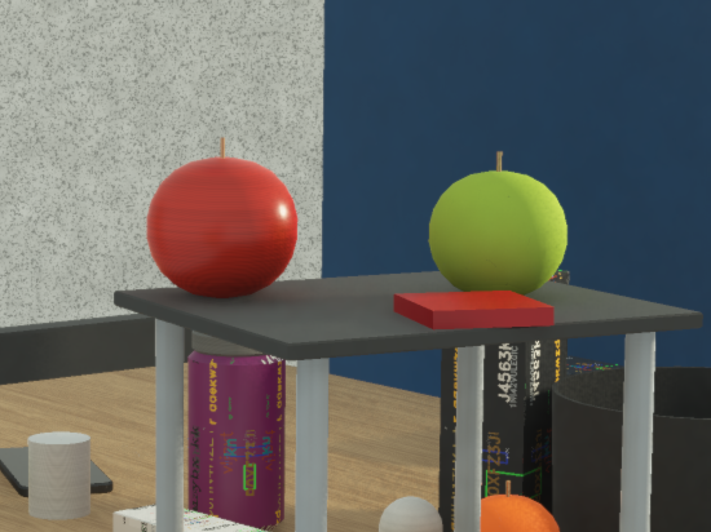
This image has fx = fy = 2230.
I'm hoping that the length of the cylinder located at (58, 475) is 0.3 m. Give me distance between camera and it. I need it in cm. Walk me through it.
Physical size ≈ 6.3 cm
Opposite edges: (59, 433), (59, 519)
Size in pixels = 519 − 433 = 86 px
Depth = focal length × physical size / size in pixels = 2230 × 6.3 / 86 = 163.4 cm
